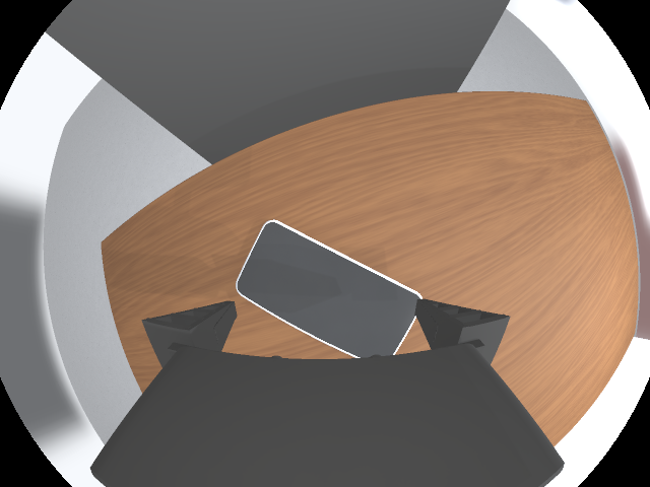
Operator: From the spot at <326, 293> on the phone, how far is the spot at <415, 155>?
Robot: about 0.141 m
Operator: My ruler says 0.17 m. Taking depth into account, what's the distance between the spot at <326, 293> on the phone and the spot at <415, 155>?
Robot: 0.17 m
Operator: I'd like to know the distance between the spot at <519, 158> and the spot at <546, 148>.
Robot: about 0.097 m
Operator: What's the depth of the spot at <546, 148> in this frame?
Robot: about 0.194 m
